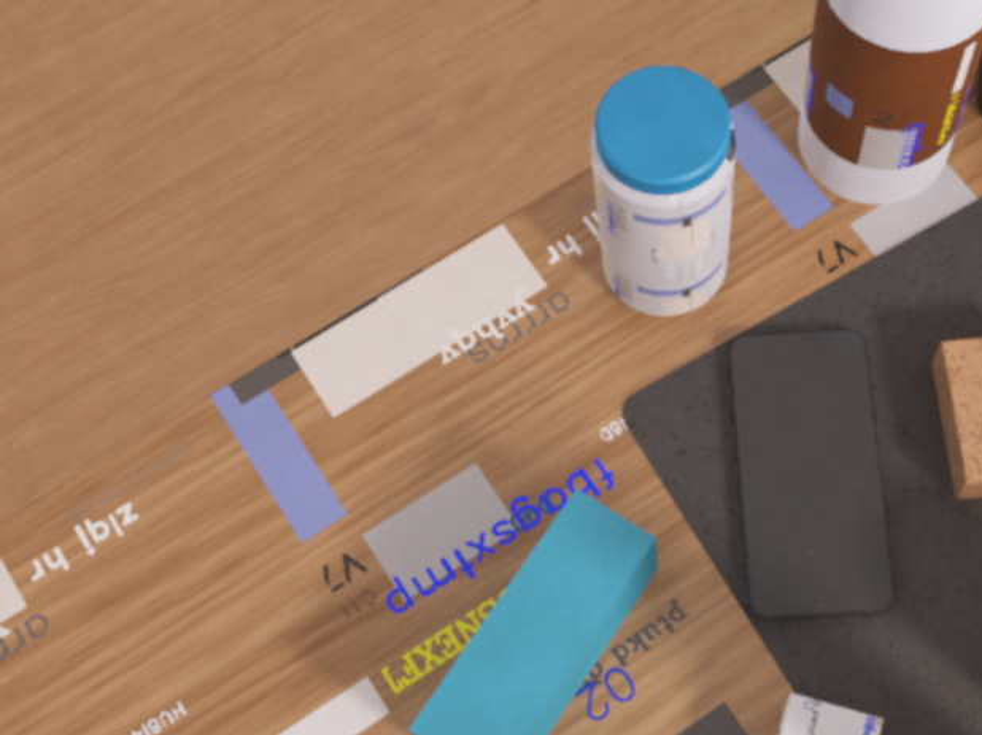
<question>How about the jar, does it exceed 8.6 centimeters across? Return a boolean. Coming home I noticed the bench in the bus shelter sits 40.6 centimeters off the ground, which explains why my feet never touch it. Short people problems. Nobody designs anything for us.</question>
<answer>false</answer>
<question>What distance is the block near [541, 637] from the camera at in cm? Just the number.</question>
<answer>72.4</answer>
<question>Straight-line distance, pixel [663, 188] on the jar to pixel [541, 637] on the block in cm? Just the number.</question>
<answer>21.9</answer>
